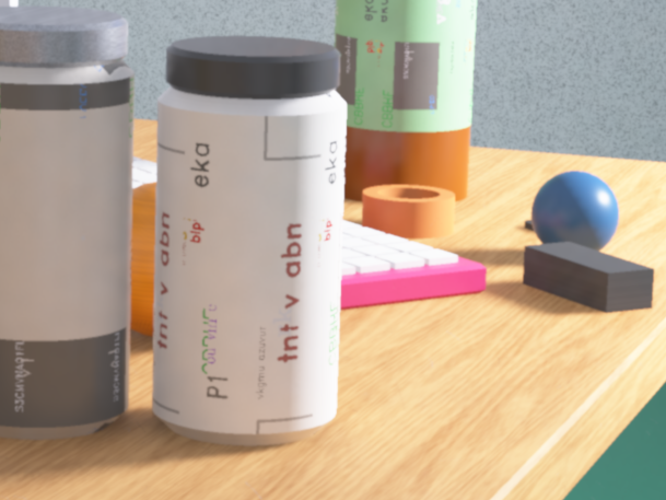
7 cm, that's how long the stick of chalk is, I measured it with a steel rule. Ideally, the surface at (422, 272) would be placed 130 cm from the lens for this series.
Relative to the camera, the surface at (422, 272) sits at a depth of 116 cm.
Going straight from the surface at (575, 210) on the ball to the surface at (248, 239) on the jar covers 37 cm.
